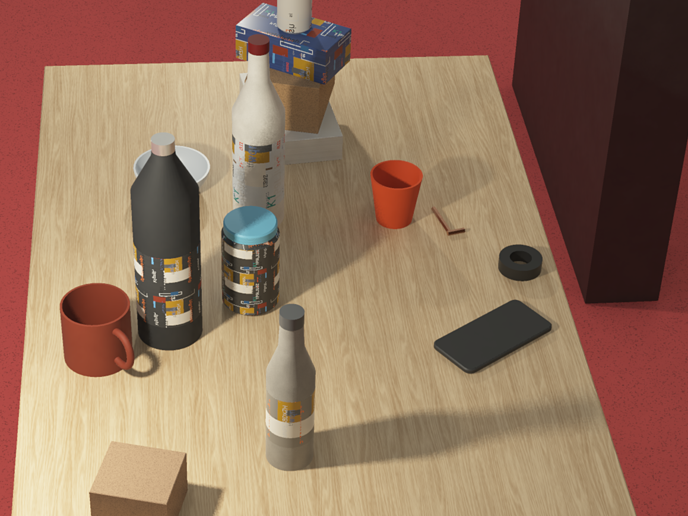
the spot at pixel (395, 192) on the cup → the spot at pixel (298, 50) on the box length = 0.29 metres
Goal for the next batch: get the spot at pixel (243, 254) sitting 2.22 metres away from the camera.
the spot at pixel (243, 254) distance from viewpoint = 2.3 metres
